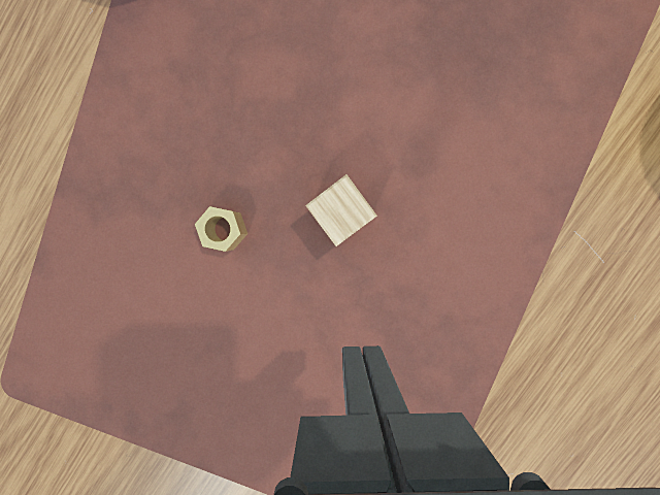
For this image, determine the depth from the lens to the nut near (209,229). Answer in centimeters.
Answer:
Estimated at 16.6 cm.
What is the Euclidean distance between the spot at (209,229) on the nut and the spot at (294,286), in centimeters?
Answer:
They're about 6.7 cm apart.
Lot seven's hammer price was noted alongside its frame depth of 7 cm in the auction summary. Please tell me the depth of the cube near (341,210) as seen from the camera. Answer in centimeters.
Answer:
The camera is 14.1 cm from the cube near (341,210).
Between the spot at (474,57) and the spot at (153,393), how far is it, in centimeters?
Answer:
Around 31.7 cm.
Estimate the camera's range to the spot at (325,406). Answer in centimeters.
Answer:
17.9 cm.
